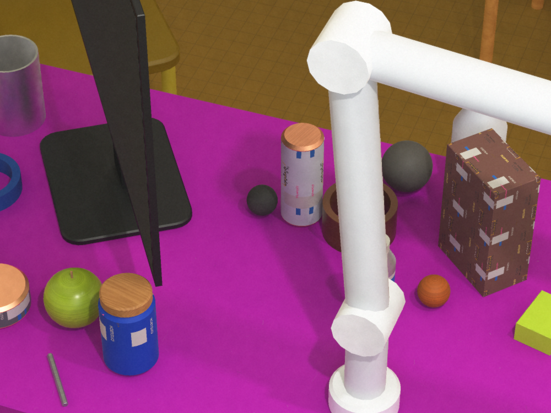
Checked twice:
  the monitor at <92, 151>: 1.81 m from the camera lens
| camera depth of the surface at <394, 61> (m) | 1.27 |
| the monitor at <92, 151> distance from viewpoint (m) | 1.81 |
